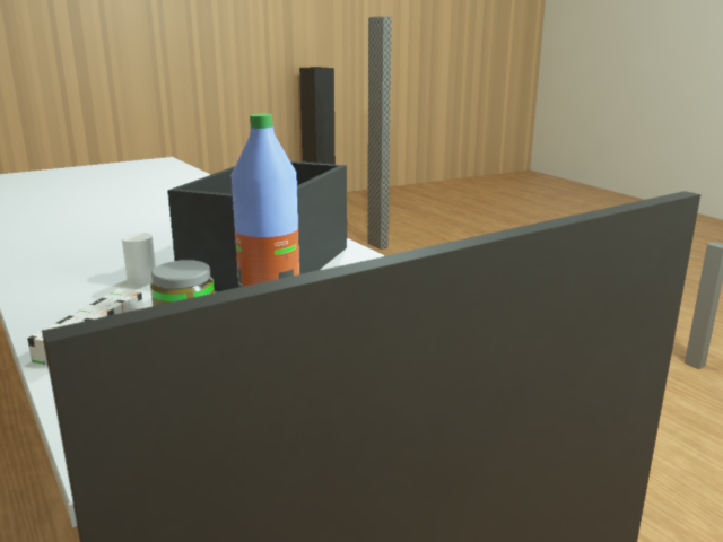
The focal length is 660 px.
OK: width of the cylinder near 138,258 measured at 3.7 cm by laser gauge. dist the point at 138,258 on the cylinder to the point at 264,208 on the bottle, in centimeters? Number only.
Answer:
26.6
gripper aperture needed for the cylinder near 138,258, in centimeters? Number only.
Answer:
3.7
